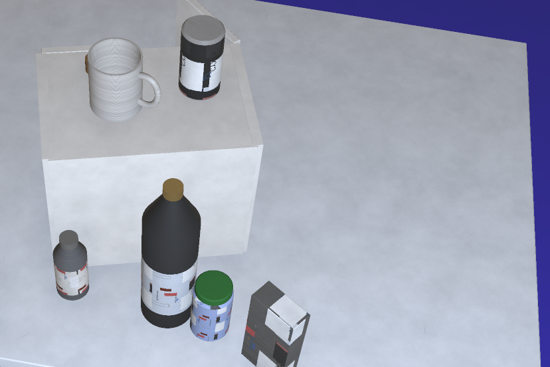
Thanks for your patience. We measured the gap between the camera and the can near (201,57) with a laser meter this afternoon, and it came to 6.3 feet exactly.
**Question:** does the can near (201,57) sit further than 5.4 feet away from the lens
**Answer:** yes

